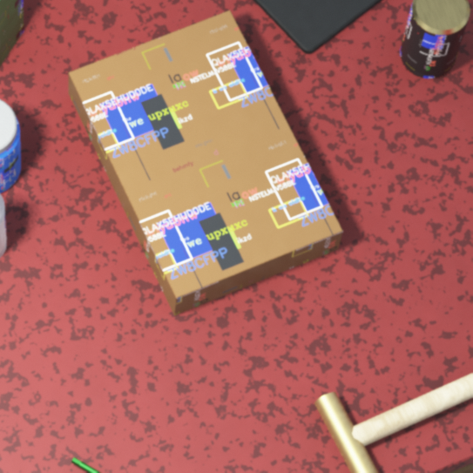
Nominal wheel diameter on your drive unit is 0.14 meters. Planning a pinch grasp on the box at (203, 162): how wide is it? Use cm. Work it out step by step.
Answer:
Depth ≈ 299.2 cm
Edges: (119, 200), (286, 121)
Size in the image = √((286 − 119)² + (200 − 121)²) = 185 px
Focal length ≈ 2620 px
Actual size = depth × size in the image / focal length = 299.2 × 185 / 2620 = 21.1 cm
